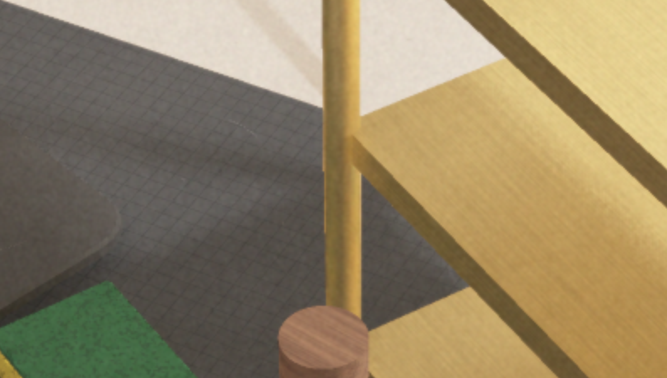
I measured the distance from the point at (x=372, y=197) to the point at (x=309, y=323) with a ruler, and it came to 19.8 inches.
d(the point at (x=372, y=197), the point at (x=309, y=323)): 19.8 inches
